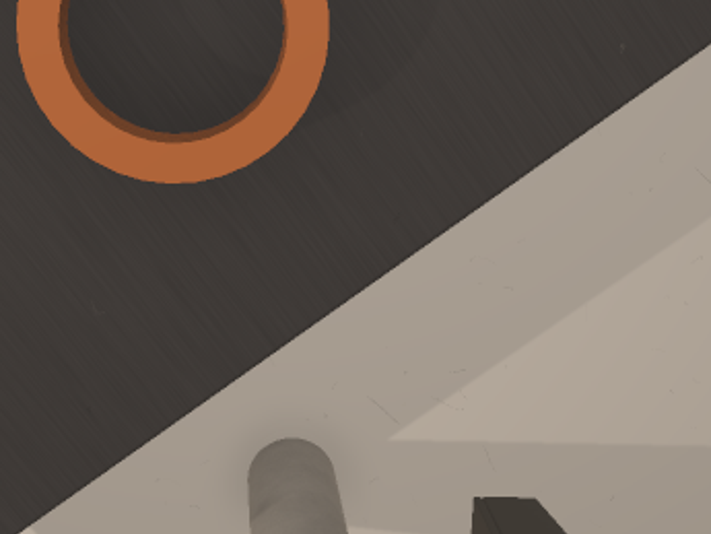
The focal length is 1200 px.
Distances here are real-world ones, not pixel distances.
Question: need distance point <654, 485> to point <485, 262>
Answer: about 0.3 m

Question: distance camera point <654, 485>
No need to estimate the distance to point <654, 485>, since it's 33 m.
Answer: That 33 m doesn't fit this picture. I'd estimate 1.28 m.

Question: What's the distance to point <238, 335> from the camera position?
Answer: about 0.44 m

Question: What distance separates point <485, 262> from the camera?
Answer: about 1.2 m

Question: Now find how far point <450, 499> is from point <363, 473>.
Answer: about 0.1 m

